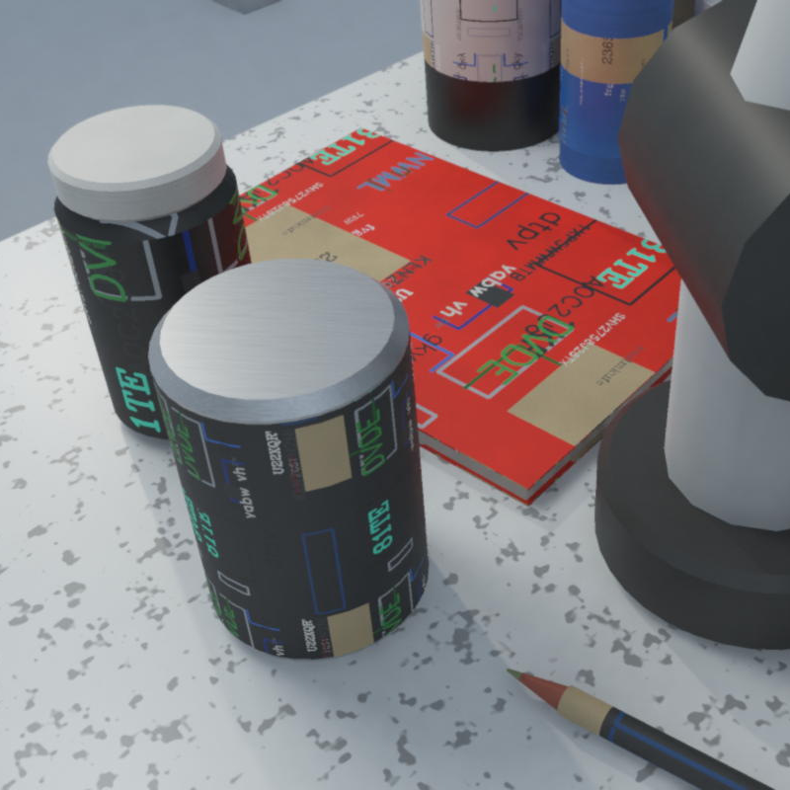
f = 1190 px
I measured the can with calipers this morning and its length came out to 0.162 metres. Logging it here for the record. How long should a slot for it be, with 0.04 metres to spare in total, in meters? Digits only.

0.202

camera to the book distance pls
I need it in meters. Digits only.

0.661

